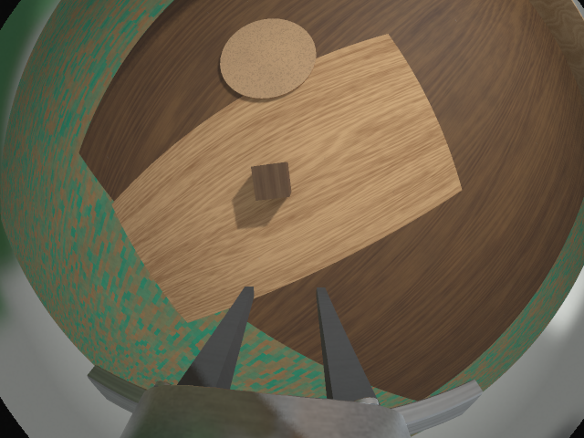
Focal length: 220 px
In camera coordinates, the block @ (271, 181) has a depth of 19cm.
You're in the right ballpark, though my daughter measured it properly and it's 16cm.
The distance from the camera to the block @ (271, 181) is 16cm.
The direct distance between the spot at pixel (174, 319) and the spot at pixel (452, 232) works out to 155cm.
